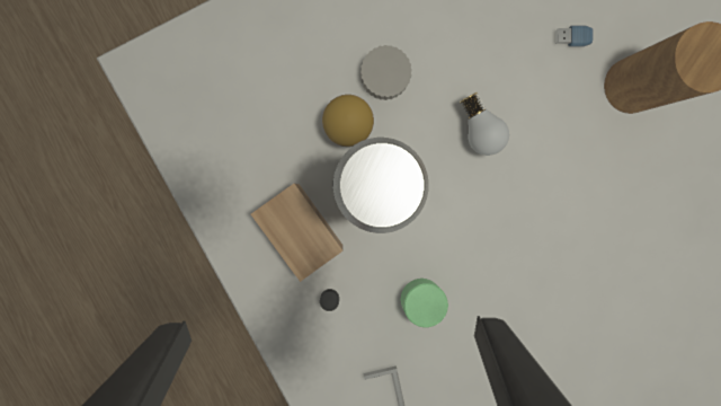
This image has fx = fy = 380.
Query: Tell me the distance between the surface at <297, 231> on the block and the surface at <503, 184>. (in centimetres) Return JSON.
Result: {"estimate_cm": 18.7}
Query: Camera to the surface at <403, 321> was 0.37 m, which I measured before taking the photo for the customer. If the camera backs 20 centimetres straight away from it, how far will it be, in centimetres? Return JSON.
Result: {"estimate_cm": 57}
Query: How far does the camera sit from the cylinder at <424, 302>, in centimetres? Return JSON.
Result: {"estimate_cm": 34.6}
